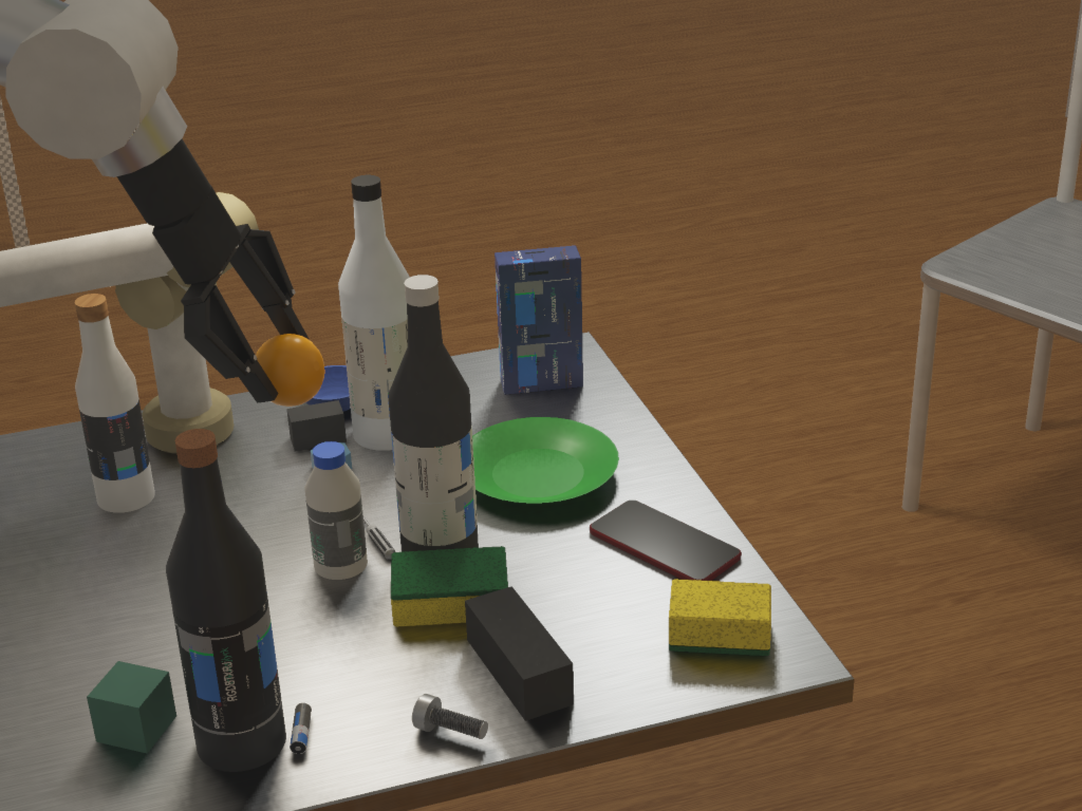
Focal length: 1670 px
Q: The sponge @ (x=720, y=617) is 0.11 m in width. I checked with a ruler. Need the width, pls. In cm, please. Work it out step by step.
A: True size = 11.0 cm (from the question)
Answer: 11.0 cm
